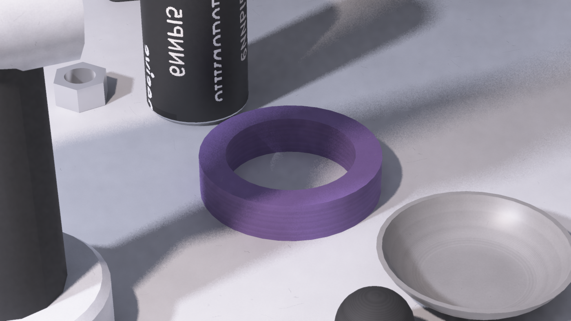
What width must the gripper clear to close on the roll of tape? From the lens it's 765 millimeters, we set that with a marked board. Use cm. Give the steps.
Distance = 76.5 cm, as given
Endpoints: (199, 173), (381, 173)
Size in the image = 381 - 199 = 182 px
Focal length ≈ 1340 px
Actual size = distance * size in the image / focal length = 76.5 * 182 / 1340 = 10.4 cm
